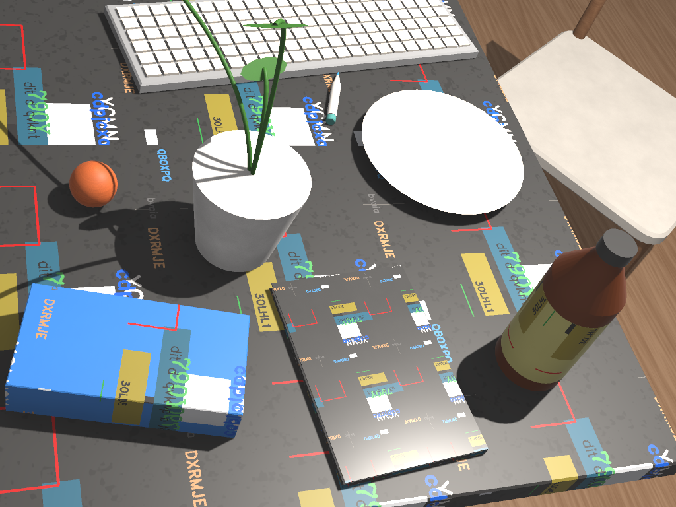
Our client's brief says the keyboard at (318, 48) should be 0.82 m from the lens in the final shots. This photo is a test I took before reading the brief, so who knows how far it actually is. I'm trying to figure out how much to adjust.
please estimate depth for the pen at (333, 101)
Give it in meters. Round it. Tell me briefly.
1.02 m.
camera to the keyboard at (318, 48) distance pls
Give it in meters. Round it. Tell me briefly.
Maybe 1.06 m.
